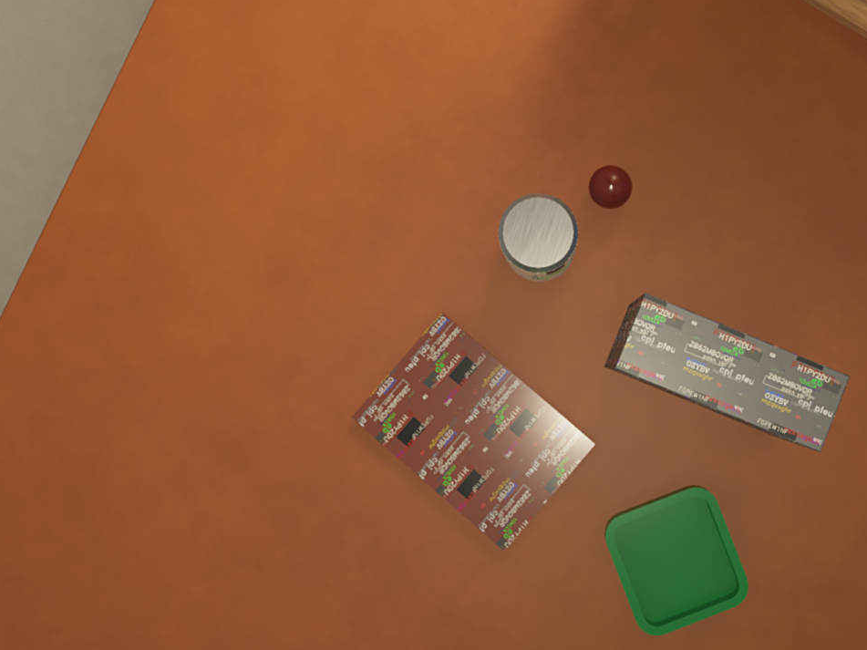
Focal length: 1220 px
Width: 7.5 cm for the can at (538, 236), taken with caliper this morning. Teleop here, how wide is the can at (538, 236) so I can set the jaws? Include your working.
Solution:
Physical size = 7.5 cm (your figure)
Answer: 7.5 cm
